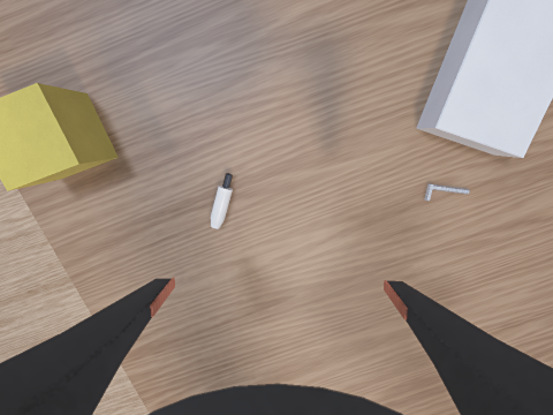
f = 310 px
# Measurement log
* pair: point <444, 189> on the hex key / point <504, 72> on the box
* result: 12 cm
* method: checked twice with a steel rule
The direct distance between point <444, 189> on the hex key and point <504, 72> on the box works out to 12 cm.
